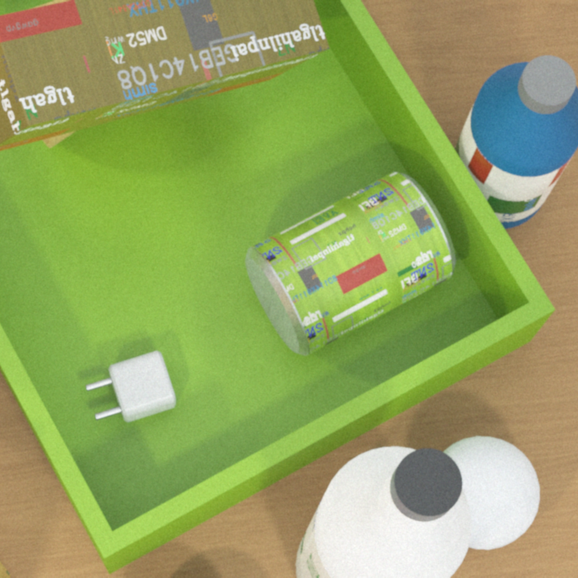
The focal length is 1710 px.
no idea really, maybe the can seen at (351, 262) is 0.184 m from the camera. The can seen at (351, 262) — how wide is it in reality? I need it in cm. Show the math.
Depth ≈ 102.7 cm
Endpoints: (323, 208), (380, 315)
Size in the image = √((380 − 323)² + (315 − 208)²) = 121 px
Actual size = depth × size in the image ÷ focal length = 102.7 × 121 ÷ 1710 = 7.3 cm
